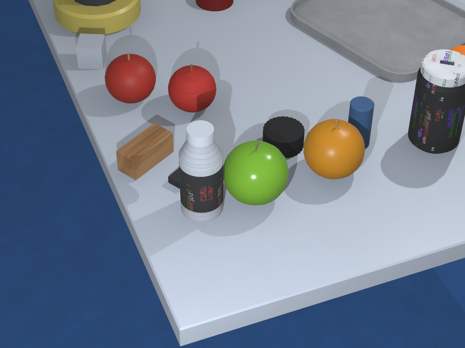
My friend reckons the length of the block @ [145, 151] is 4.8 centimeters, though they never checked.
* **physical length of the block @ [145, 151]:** 7.7 centimeters
